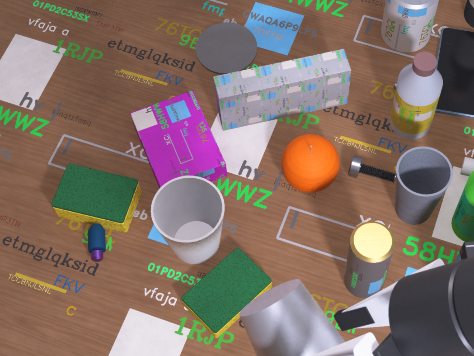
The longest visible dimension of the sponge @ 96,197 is 0.107 metres.
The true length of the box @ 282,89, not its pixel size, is 0.187 metres.
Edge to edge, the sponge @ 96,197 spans 0.073 metres.
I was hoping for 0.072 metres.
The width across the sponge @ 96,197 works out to 0.073 metres.
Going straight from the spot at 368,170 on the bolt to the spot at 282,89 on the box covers 0.162 metres.
